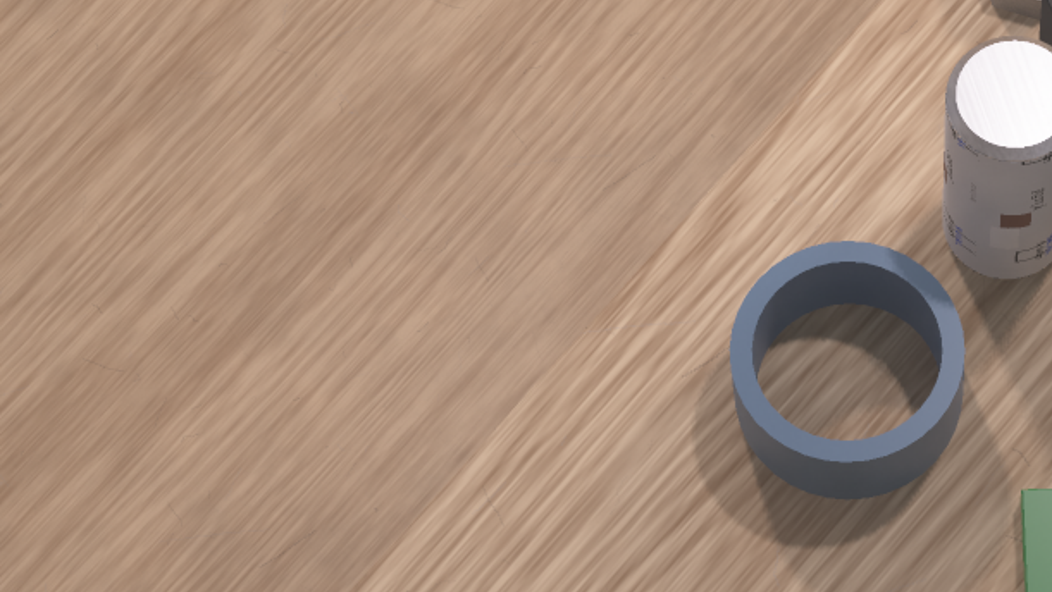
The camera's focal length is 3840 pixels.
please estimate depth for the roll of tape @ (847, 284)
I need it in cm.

157 cm

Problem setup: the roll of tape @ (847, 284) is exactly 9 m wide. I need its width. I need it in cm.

About 9 cm, going by the photo. Is 9 m a typo?

